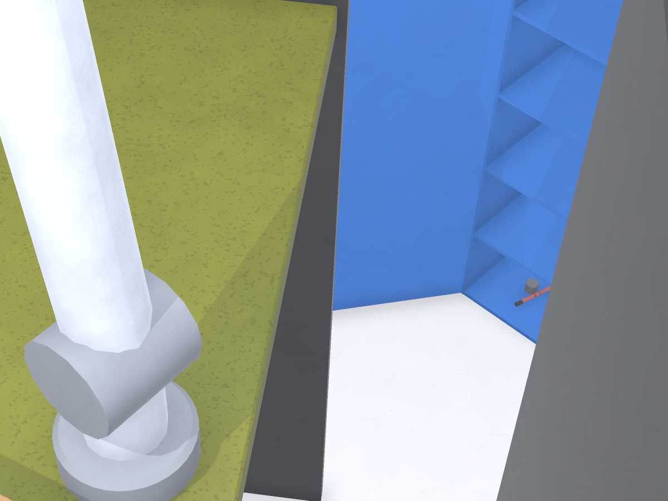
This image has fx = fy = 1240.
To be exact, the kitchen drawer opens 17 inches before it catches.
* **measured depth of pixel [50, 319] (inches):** 35.3
